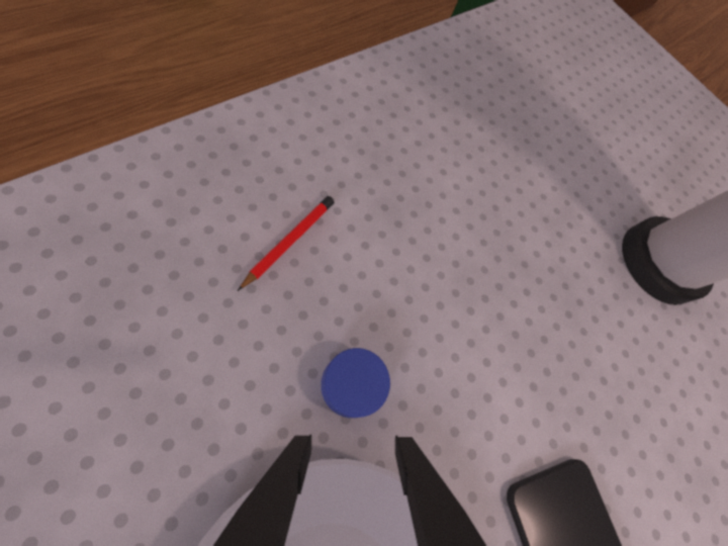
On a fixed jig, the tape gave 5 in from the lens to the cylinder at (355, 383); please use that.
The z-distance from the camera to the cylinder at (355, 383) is 5 in.
